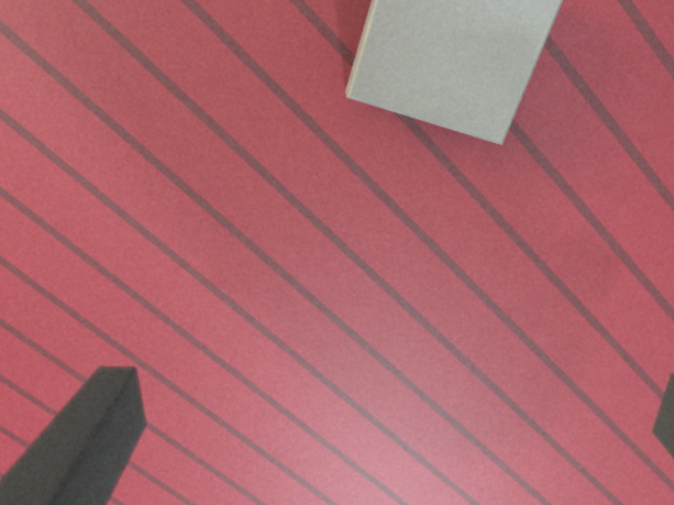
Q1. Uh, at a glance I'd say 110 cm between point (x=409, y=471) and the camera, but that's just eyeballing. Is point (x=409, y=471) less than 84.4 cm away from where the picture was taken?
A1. yep

